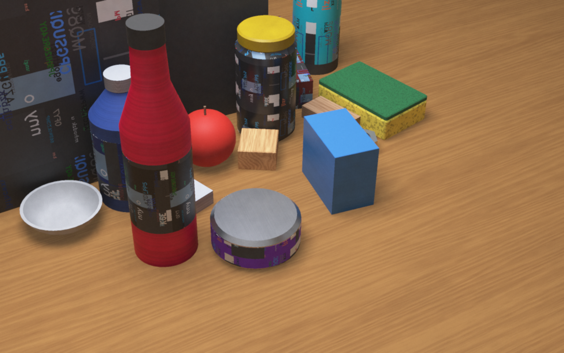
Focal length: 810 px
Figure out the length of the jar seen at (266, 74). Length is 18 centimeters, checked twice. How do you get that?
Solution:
Actual span ≈ 18.0 cm, as given
No estimate is needed, so the answer is 18.0 cm.
